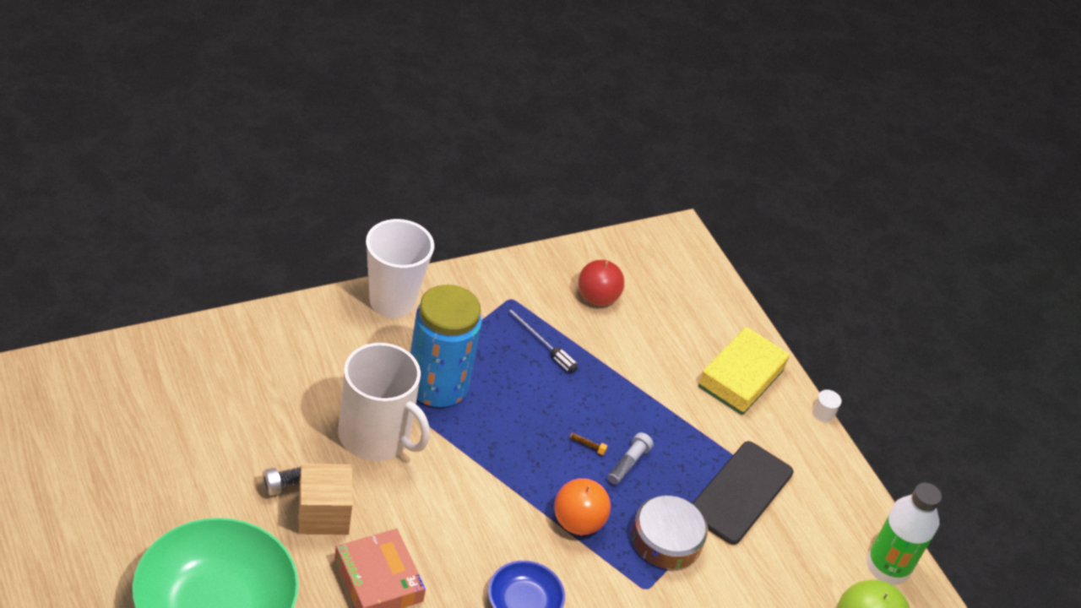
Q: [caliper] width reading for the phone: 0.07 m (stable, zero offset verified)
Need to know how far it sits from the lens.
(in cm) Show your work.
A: Actual size ≈ 7.0 cm (as stated)
Edge pixels: (718, 473), (764, 510)
Size in the image = sqrt((764 - 718)^2 + (510 - 473)^2) = 59 px
Focal length ≈ 1610 px
Depth = focal length * actual size / size in the image = 1610 * 7.0 / 59 = 191.0 cm
